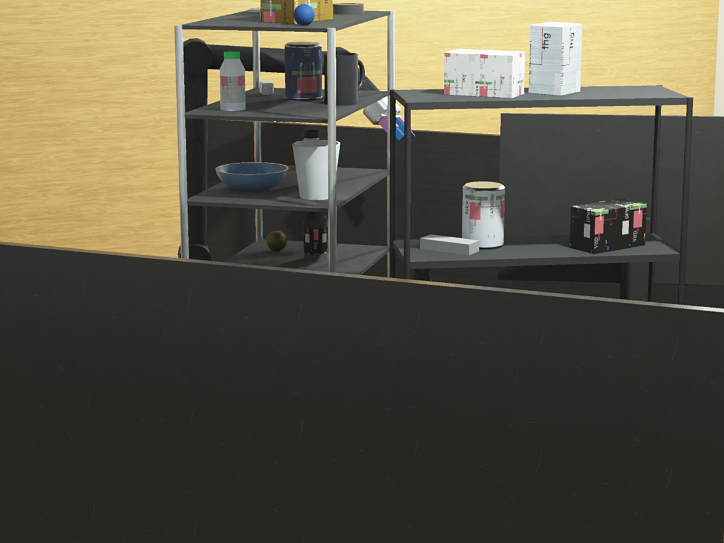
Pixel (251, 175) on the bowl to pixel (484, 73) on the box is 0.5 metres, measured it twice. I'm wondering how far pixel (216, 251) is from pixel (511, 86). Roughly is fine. Roughly 1.4 metres
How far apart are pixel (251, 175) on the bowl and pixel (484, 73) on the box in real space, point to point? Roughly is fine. 0.5 metres
